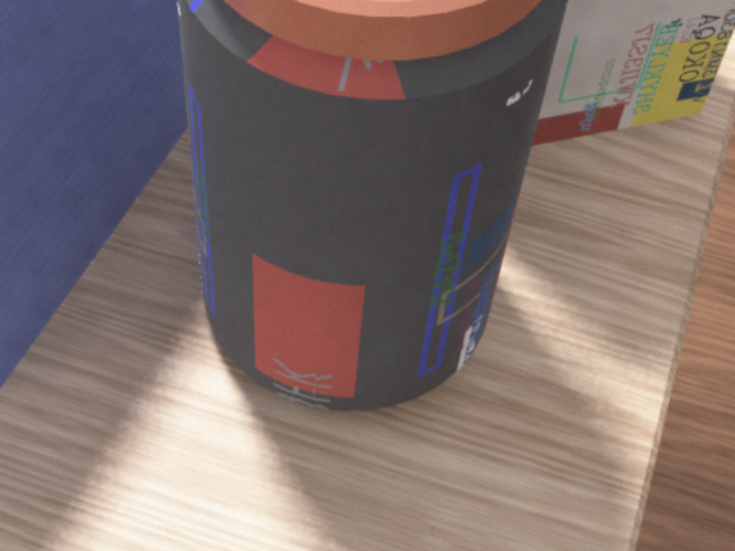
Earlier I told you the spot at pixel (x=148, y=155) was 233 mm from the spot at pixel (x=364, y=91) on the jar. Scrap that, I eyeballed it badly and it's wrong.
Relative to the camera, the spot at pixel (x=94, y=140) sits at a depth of 342 mm.
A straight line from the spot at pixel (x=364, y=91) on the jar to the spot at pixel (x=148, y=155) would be 153 mm long.
